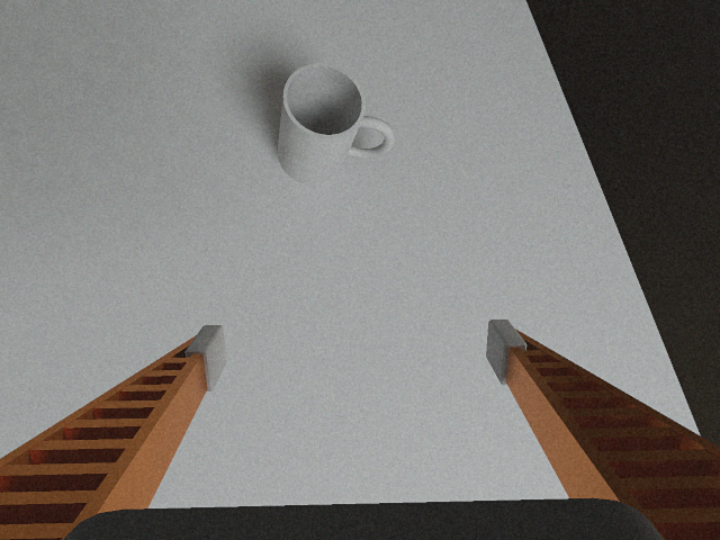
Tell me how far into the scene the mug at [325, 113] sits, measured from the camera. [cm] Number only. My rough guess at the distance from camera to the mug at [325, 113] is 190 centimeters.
45.3
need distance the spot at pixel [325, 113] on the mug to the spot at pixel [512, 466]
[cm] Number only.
37.9
